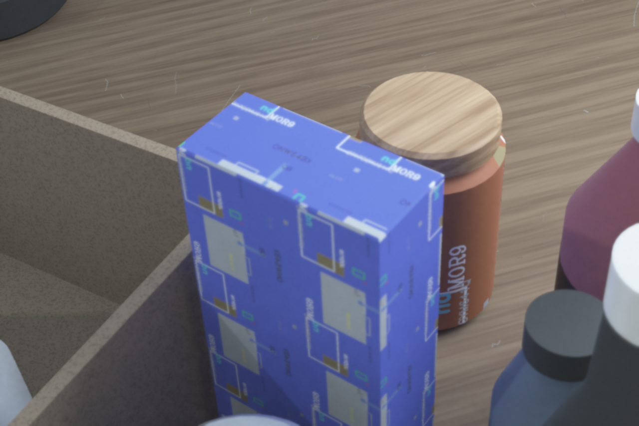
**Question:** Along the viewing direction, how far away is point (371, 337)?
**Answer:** 38.7 centimeters

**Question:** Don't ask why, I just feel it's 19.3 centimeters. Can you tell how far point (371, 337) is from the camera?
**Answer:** 38.7 centimeters

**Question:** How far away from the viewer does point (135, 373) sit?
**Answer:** 43.8 centimeters

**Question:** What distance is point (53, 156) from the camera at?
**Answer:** 53.4 centimeters

